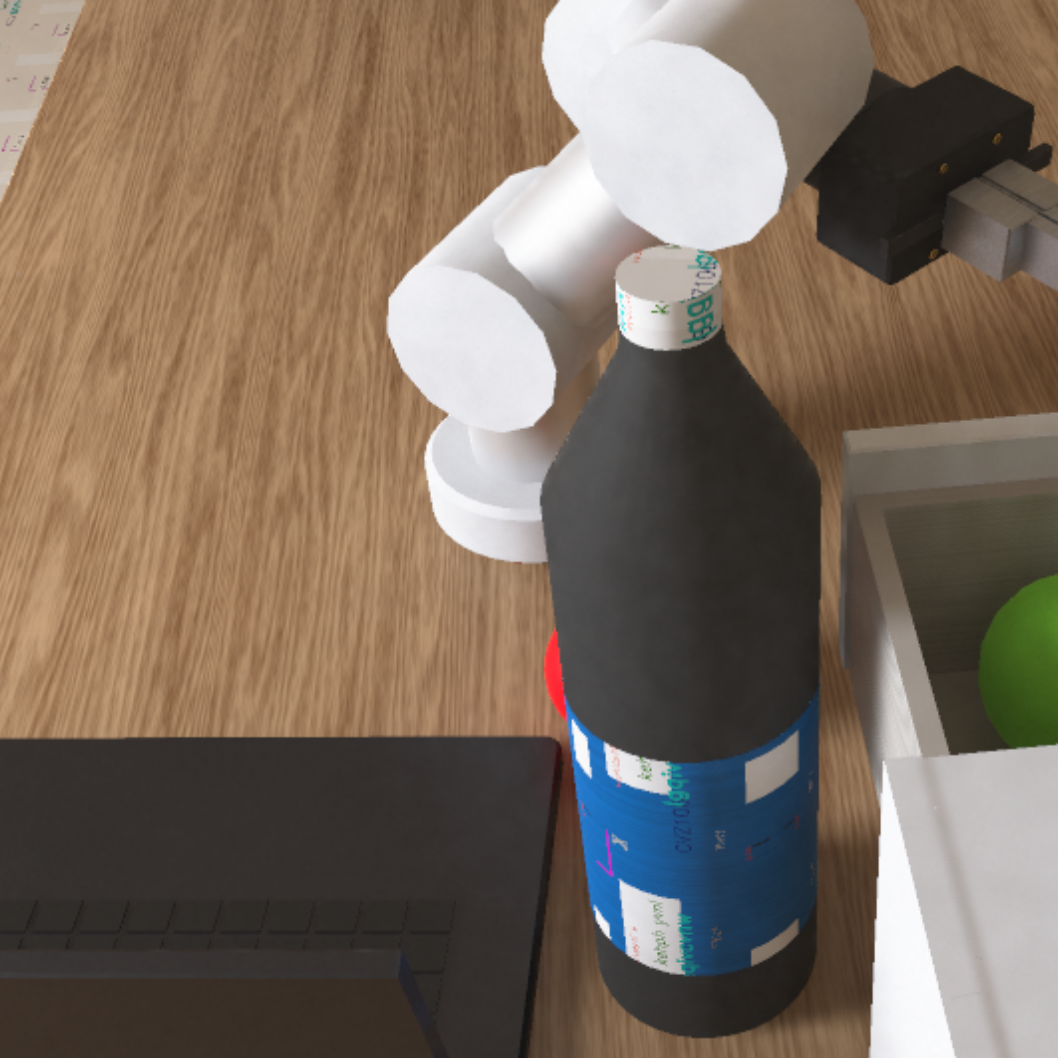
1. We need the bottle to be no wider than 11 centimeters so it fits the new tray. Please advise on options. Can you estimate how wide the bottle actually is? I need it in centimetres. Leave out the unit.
8
